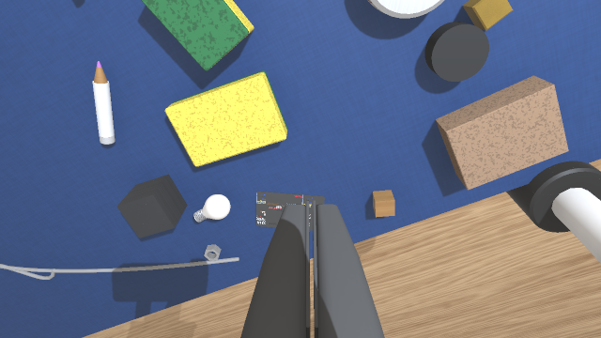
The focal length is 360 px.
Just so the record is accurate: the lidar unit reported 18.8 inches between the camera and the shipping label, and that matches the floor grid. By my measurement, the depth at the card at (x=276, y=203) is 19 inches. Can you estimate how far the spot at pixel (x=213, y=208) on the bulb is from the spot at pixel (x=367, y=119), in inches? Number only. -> 8.7
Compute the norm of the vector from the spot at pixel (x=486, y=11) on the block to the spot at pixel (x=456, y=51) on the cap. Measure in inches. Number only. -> 1.6
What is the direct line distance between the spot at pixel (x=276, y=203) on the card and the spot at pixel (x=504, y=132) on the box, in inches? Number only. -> 11.2
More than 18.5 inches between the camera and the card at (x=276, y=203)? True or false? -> true
